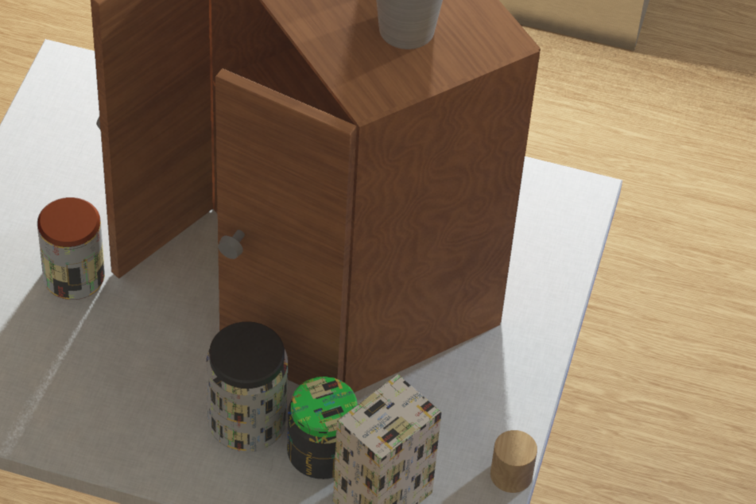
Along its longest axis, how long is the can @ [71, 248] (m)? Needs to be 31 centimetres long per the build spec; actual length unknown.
0.13
